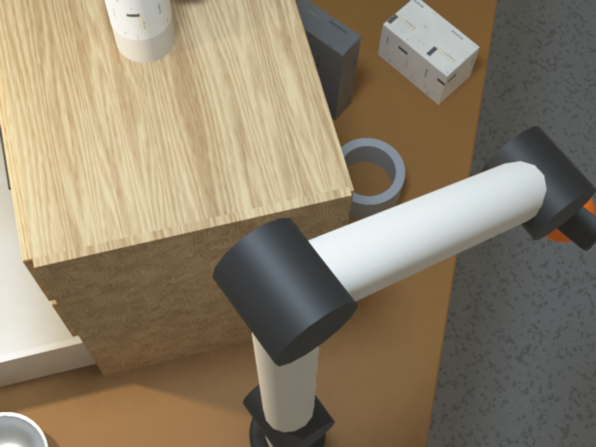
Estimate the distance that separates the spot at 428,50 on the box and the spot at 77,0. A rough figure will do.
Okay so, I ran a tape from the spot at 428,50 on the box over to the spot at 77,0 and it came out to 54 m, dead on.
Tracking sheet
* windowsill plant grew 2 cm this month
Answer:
I think there's been a mix-up: it looks like 54 cm, not 54 m.
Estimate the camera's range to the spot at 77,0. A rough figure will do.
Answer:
100 cm
